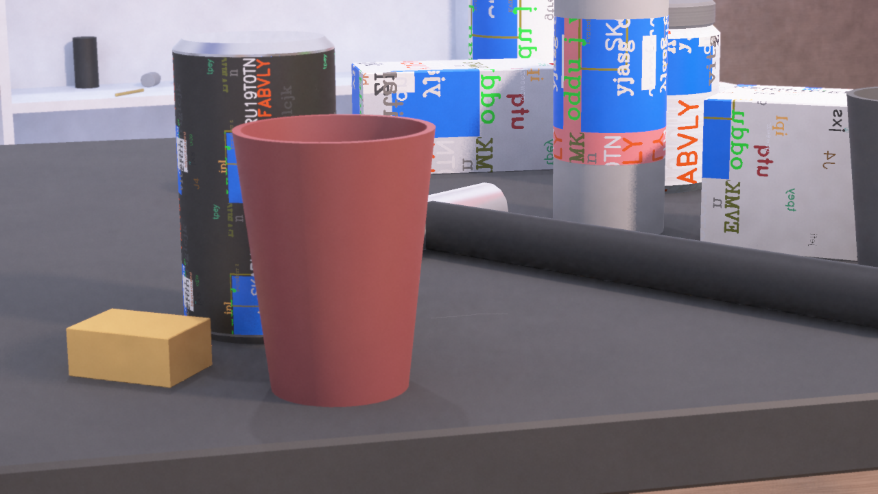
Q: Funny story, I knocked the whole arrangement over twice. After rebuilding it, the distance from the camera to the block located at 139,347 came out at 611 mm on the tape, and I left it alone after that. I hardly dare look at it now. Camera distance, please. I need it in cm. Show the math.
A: Depth ≈ 61.1 cm (your figure)
Answer: 61.1 cm
